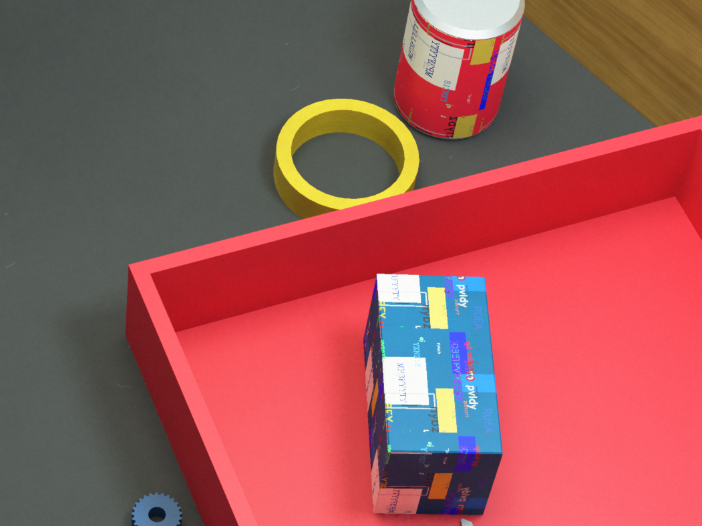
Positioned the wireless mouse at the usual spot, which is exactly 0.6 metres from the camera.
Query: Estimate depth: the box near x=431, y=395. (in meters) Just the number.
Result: 1.25
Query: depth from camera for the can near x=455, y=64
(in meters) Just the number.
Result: 1.4
